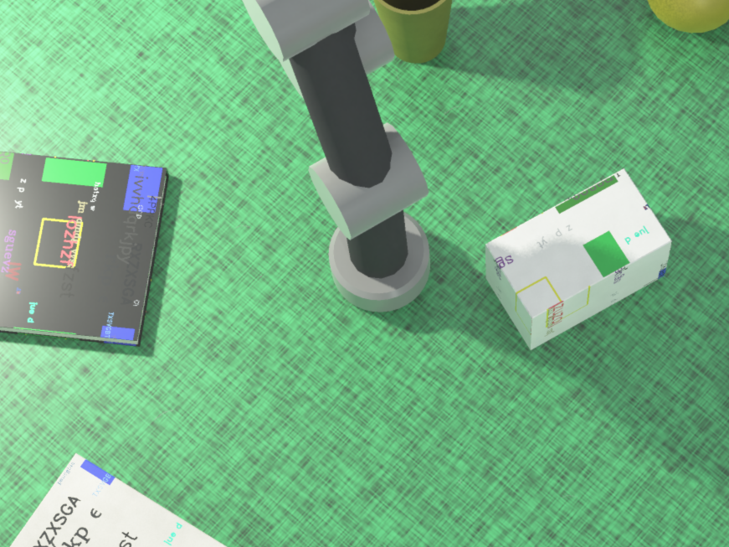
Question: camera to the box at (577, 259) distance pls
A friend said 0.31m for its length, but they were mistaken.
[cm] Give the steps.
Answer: Physical size ≈ 13.3 cm
Edges: (500, 301), (654, 215)
Apparent size = √((654 − 500)² + (301 − 215)²) = 176 px
Focal length ≈ 2140 px
Distance = focal length × physical size ÷ apparent size = 2140 × 13.3 ÷ 176 = 161.7 cm
